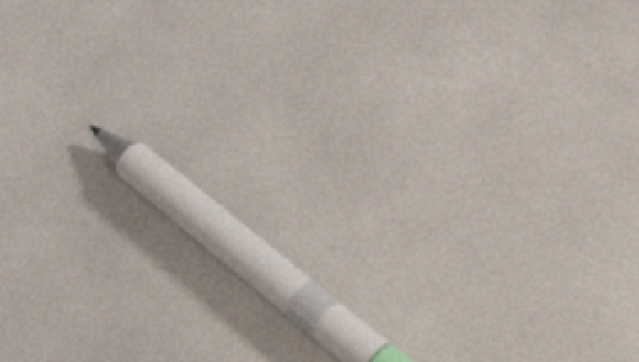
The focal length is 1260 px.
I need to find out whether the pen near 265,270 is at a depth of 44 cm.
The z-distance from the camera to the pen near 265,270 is 28.3 cm.
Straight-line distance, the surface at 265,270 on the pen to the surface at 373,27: 6.8 cm.
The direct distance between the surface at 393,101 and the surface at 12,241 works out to 10.2 cm.
